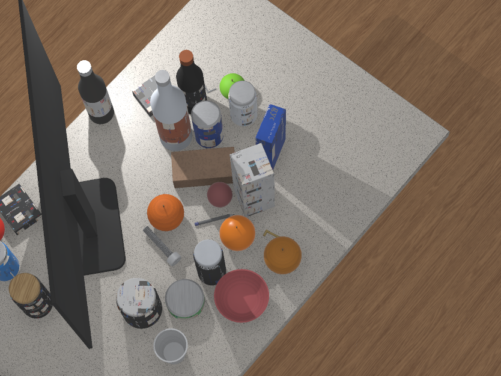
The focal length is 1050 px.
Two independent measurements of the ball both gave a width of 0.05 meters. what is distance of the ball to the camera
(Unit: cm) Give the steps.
Actual size ≈ 5.0 cm (from the question)
Opposite edges: (207, 194), (232, 194)
Size in pixels = 232 − 207 = 25 px
Depth = focal length × actual size / size in pixels = 1050 × 5.0 / 25 = 210.0 cm
